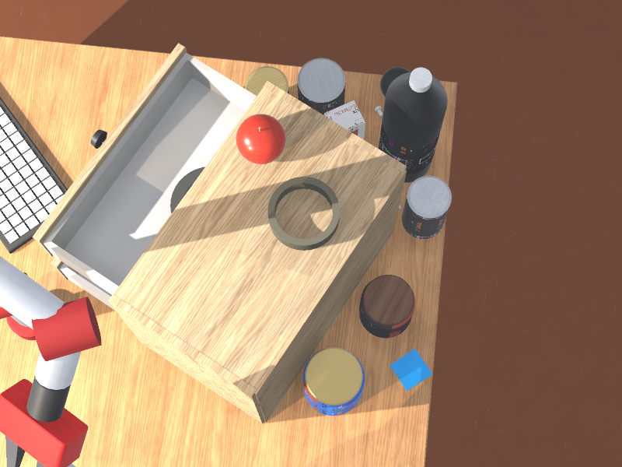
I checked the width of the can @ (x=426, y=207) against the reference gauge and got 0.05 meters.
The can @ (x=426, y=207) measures 0.05 meters across.
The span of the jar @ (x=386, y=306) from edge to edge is 0.07 meters.
